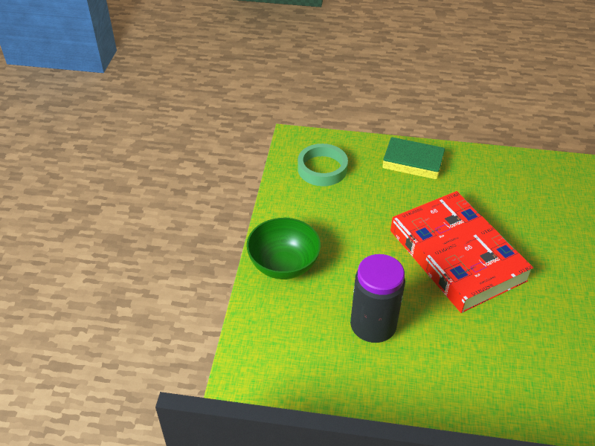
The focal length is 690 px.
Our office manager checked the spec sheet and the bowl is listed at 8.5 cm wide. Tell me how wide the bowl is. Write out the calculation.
Physical size ≈ 8.5 cm (your figure)
There's nothing to calculate: the width is 8.5 cm.
